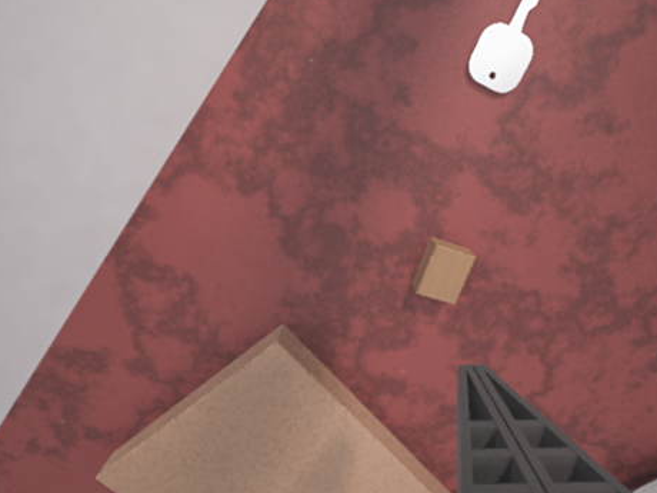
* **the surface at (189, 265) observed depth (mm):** 225
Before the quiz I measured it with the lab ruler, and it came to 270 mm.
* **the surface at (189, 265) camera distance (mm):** 270
